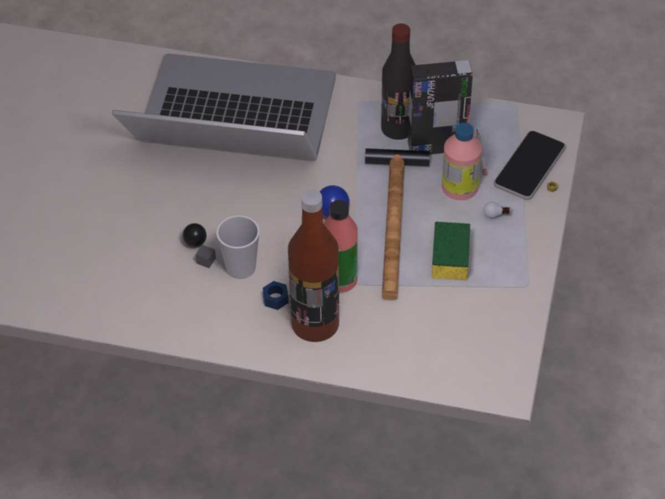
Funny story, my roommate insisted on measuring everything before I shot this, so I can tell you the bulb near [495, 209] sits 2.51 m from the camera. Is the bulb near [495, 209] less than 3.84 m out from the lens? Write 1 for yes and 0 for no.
1
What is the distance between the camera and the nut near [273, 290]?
About 2.43 m.
